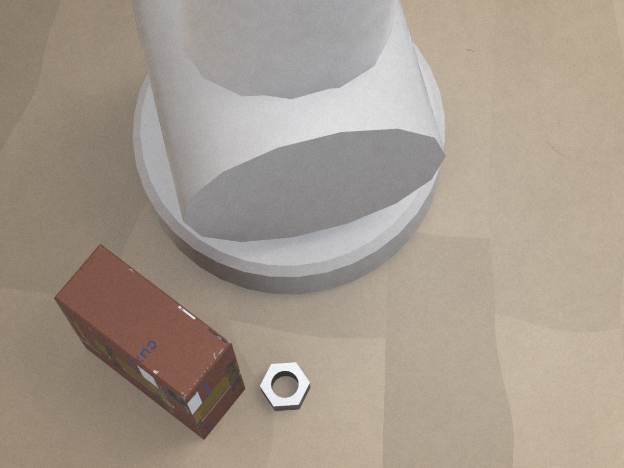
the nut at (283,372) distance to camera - 73.7 cm.
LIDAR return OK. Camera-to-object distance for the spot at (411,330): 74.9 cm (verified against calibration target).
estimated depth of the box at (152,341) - 66.6 cm.
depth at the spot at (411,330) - 74.9 cm.
